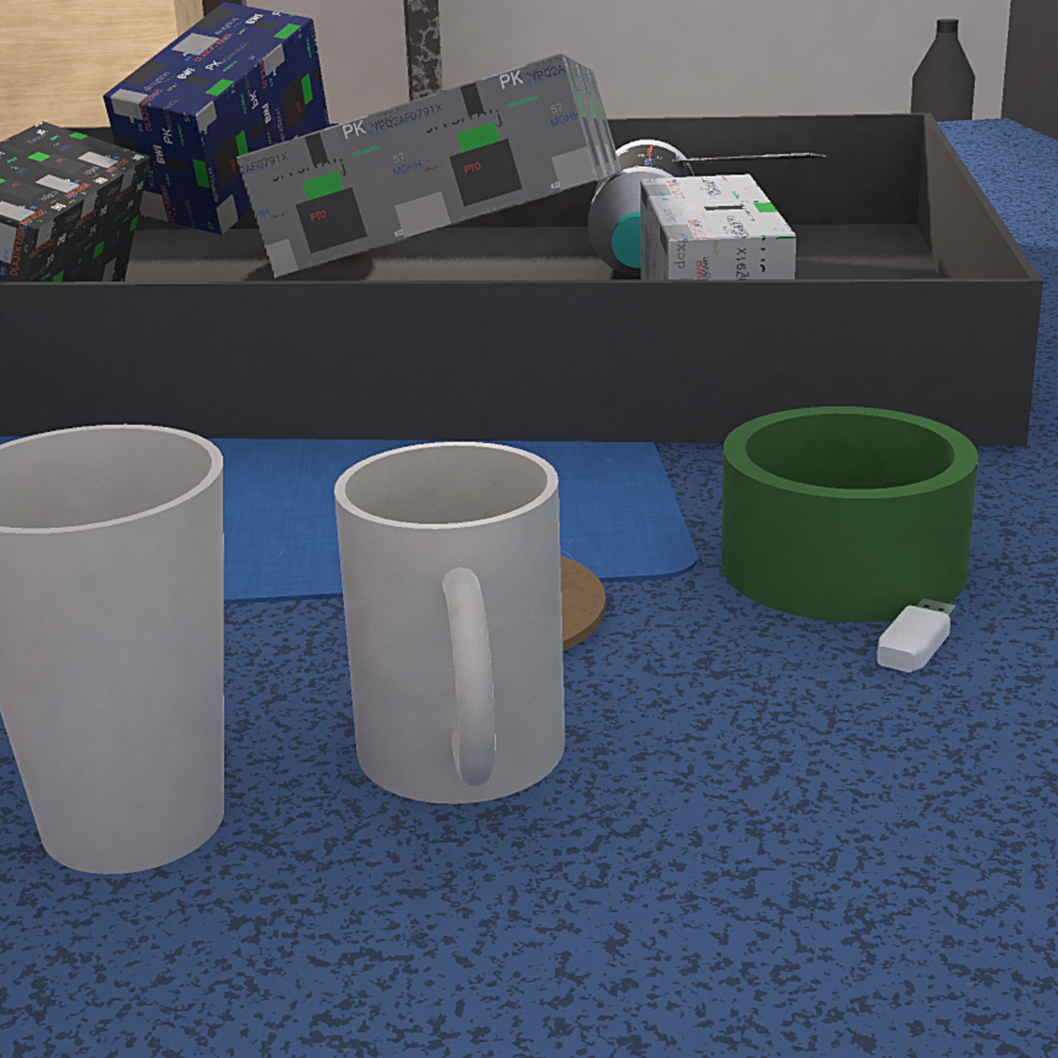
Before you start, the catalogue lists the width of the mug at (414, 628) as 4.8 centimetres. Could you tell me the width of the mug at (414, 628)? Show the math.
True size ~ 4.8 cm, as given
No estimate is needed, so the answer is 4.8 cm.
